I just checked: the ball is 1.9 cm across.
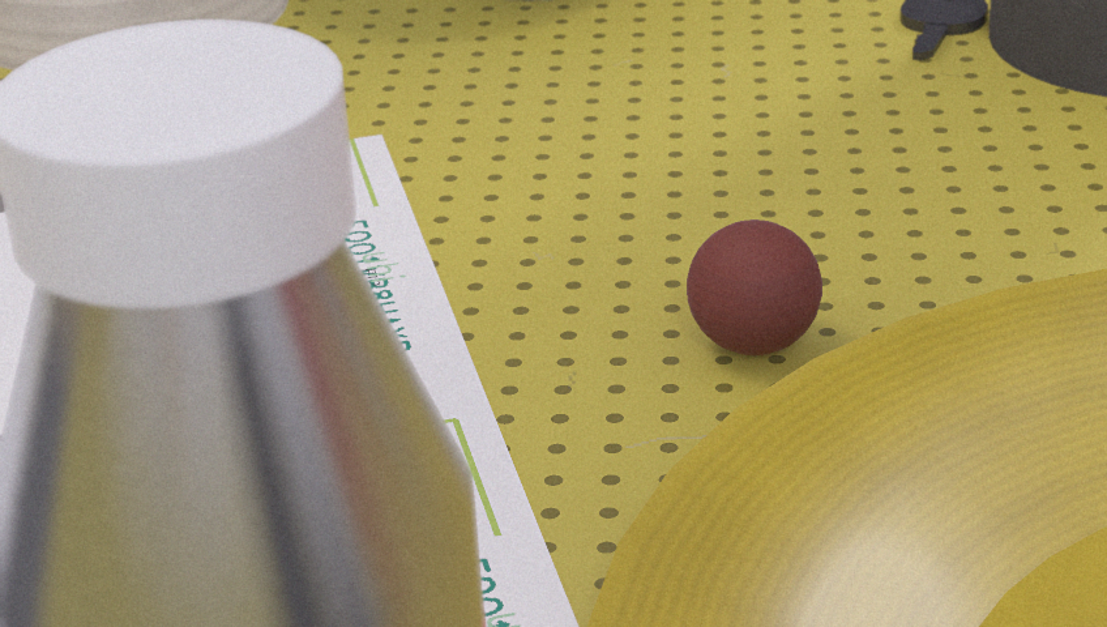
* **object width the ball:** 1.9 cm
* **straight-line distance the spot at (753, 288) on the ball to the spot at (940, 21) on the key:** 13.1 cm
